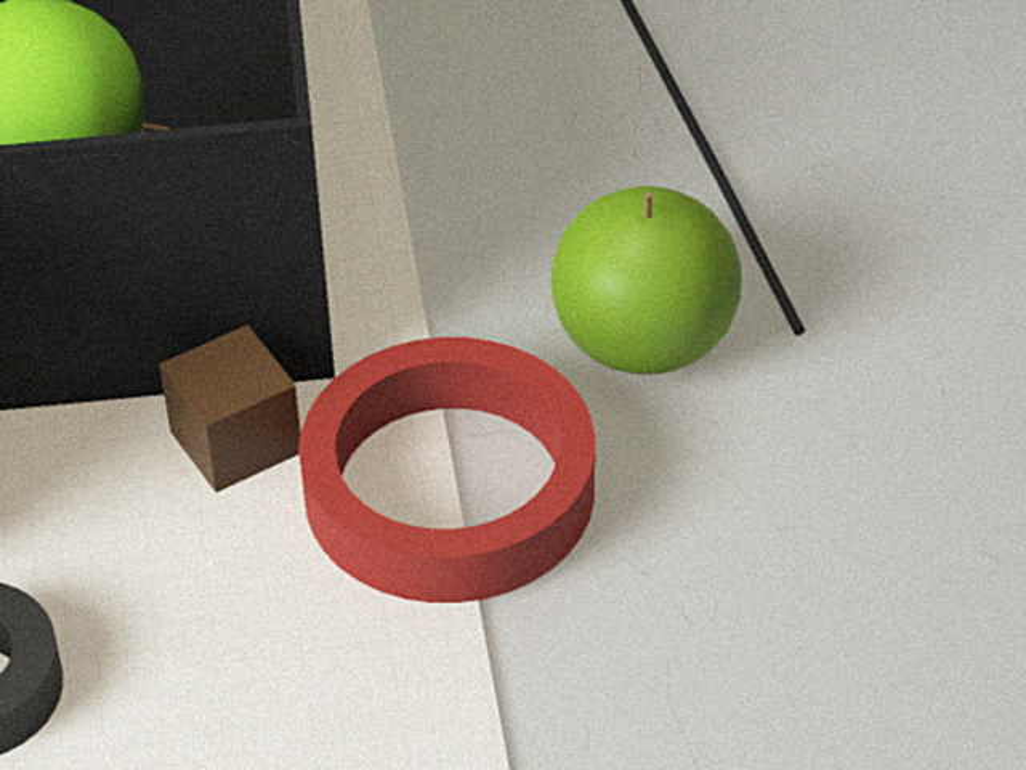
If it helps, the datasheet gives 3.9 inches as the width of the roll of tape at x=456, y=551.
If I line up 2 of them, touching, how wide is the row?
7.8 inches.
